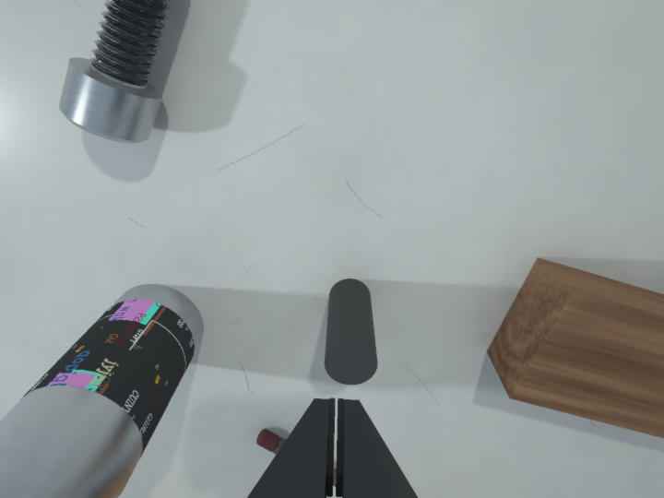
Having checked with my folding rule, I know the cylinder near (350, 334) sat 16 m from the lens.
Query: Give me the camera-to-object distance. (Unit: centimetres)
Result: That 16 m doesn't fit this picture. I'd estimate 16 centimetres.
